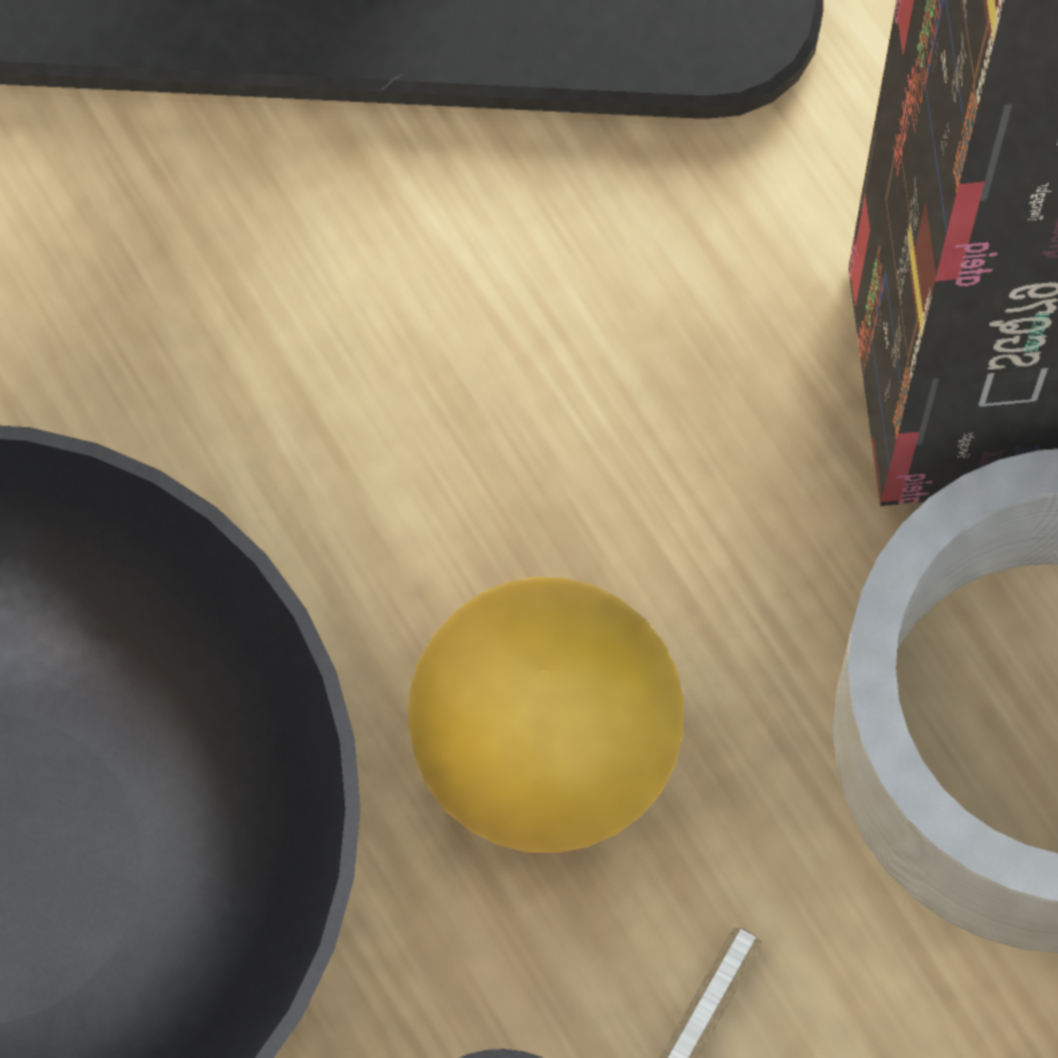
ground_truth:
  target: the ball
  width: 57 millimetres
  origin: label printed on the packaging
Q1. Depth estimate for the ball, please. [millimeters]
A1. 695 millimetres

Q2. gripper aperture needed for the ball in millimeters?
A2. 57 millimetres

